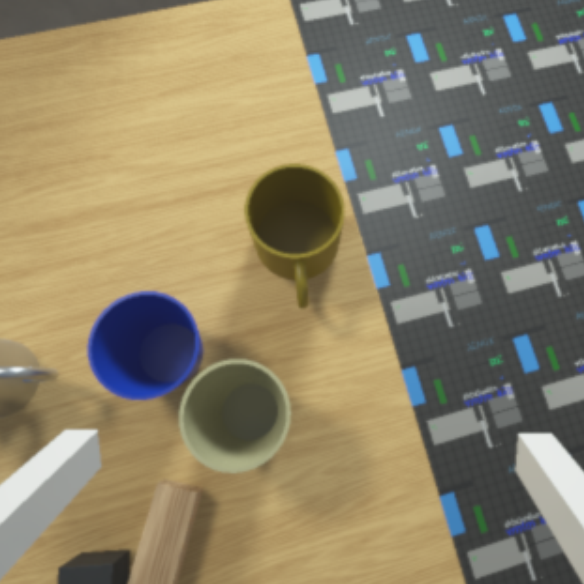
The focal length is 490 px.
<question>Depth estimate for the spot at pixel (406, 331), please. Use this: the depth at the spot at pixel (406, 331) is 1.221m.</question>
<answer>1.221m</answer>
